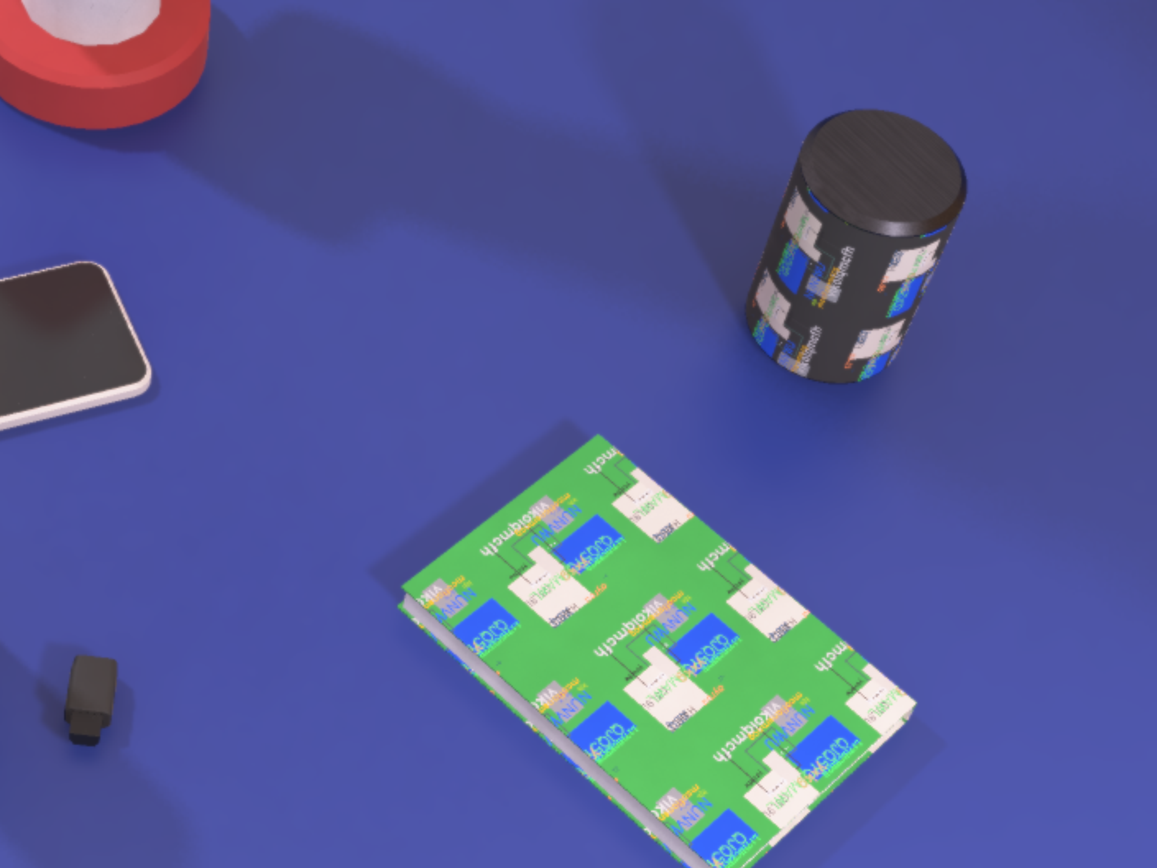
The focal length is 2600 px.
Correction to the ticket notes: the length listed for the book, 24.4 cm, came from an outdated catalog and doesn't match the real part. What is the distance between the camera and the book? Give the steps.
Real size ≈ 18.3 cm
Opposite edges: (498, 511), (819, 802)
Size in the image = √((819 - 498)² + (802 - 511)²) = 433 px
Depth = focal length × real size / size in the image = 2600 × 18.3 / 433 = 109.9 cm
